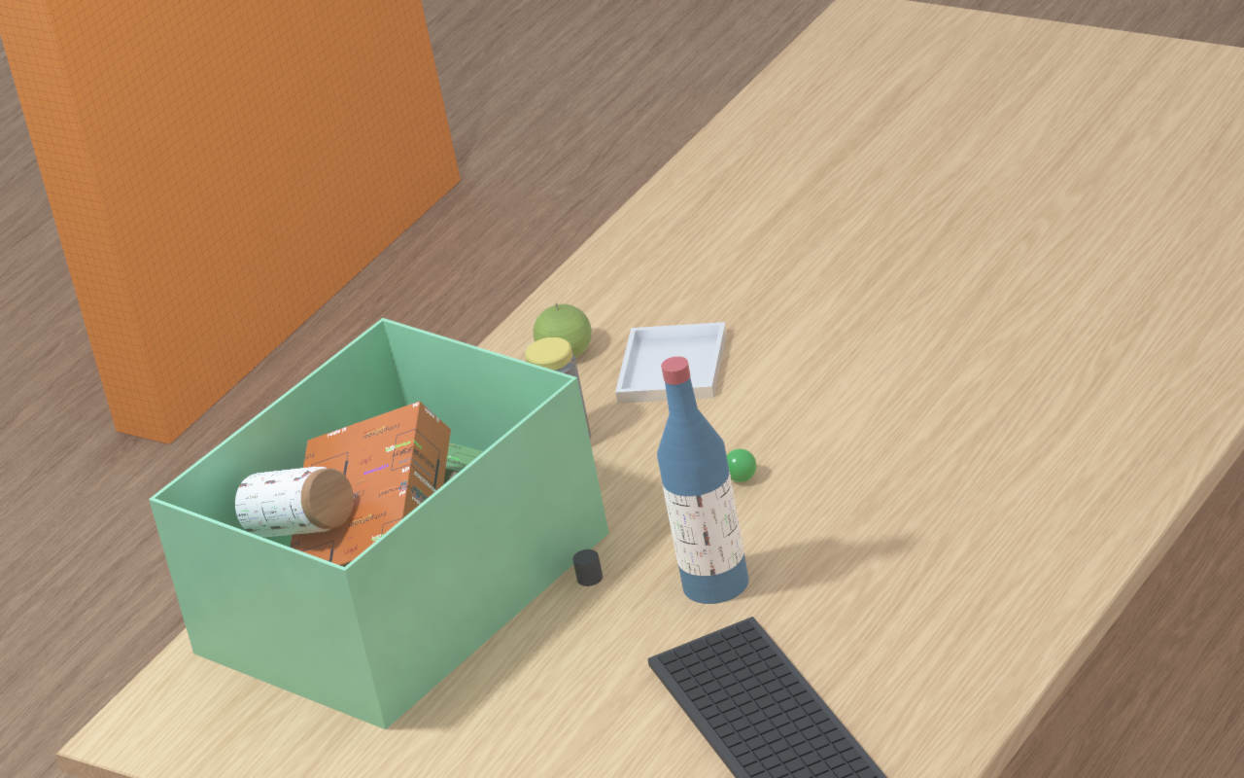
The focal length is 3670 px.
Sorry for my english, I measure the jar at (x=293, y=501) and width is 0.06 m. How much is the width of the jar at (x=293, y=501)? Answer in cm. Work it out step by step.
True span ≈ 6.0 cm (given)
So the width is 6.0 cm.
